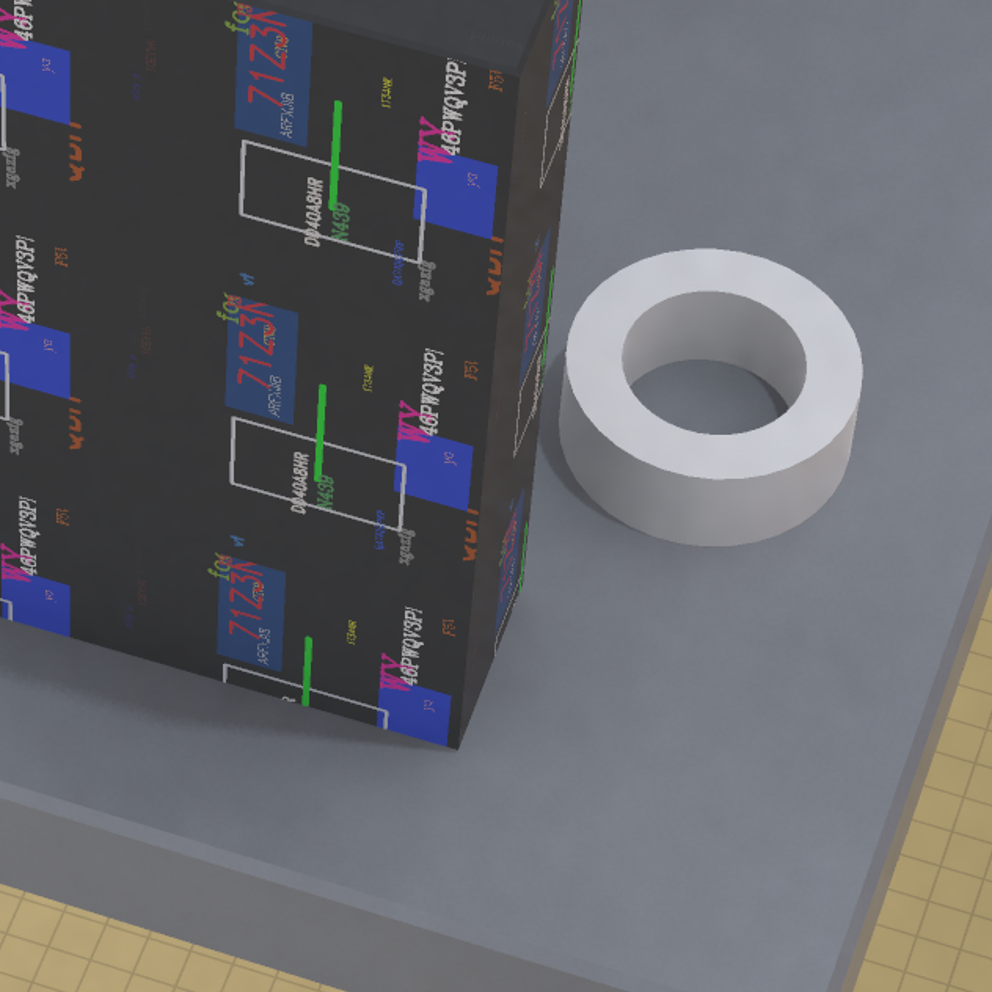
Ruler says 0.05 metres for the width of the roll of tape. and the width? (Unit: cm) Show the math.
Actual size = 5.0 cm (given)
No estimate is needed, so the answer is 5.0 cm.
